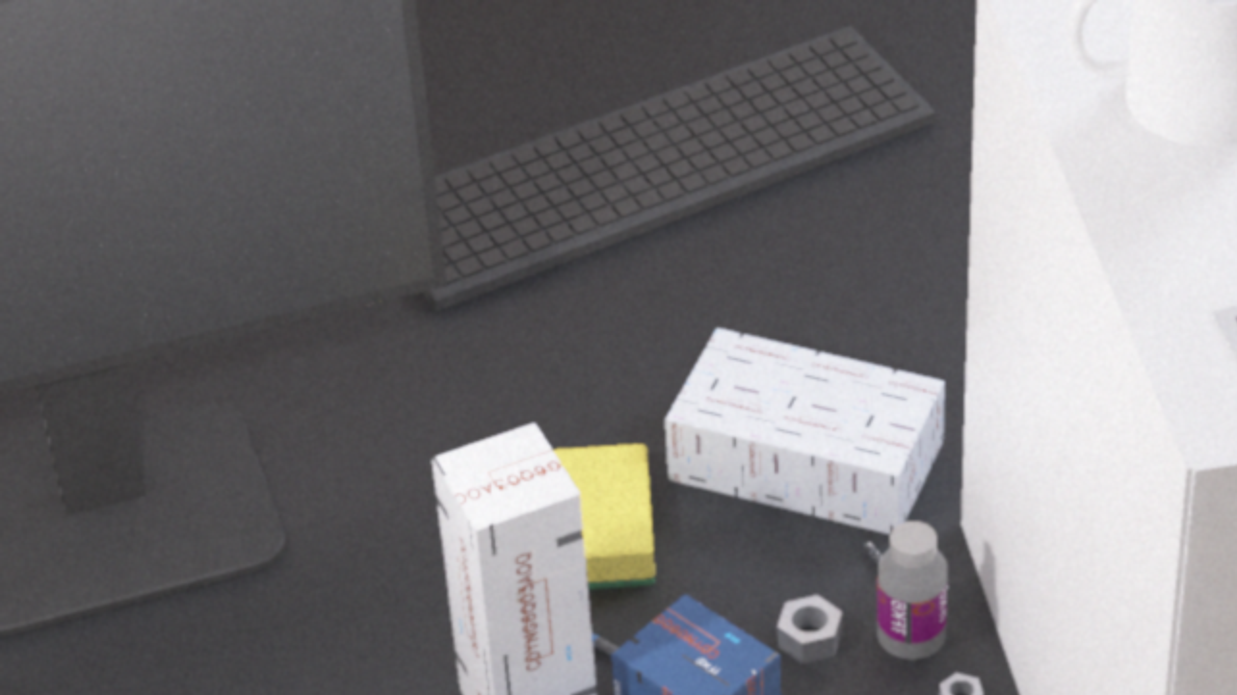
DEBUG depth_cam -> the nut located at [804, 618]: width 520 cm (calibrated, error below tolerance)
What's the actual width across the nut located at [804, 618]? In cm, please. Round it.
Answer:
Roughly 4 cm. The 520 cm figure must have the wrong number or unit.
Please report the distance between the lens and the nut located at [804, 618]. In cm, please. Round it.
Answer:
Approximately 226 cm.
